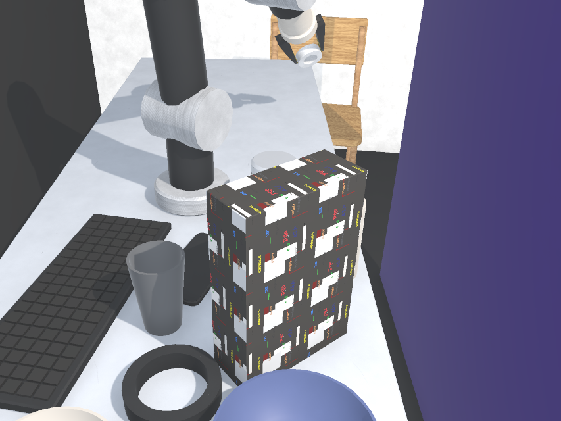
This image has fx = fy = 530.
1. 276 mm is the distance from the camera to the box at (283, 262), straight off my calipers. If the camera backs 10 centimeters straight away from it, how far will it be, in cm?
It works out to 37.6 centimeters.
